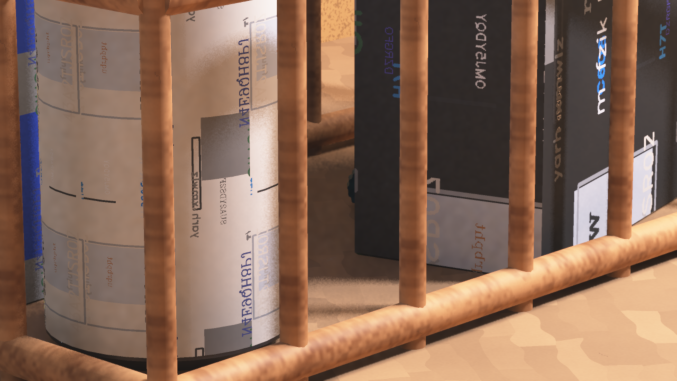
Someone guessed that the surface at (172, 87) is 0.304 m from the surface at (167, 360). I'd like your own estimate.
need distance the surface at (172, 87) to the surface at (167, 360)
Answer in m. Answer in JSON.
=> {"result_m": 0.072}
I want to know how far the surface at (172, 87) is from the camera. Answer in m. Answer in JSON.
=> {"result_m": 0.625}
